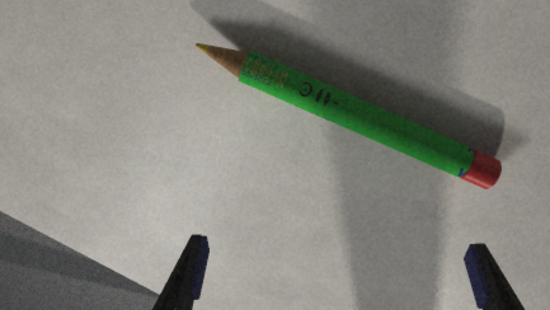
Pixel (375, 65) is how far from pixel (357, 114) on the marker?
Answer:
Approximately 0.022 metres
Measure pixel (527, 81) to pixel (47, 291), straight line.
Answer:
Approximately 2.809 metres
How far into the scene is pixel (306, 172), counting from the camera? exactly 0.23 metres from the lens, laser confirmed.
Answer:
0.23 metres
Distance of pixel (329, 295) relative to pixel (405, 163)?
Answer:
Approximately 0.125 metres
